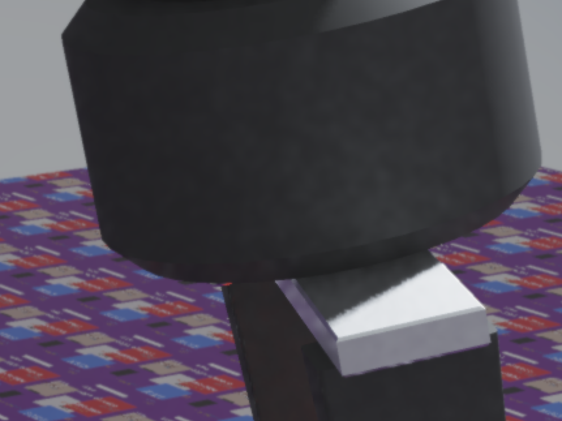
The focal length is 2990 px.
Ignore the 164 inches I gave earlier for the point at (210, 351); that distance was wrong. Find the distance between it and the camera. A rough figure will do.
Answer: 195 inches
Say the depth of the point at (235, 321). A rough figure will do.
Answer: 21 inches
